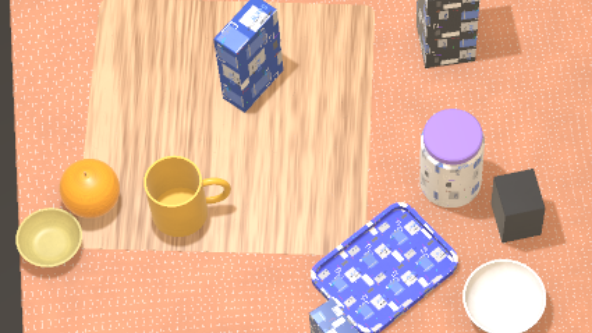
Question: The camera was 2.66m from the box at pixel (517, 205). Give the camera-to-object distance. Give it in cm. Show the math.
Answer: Depth = 266.0 cm, as given
Answer: 266.0 cm
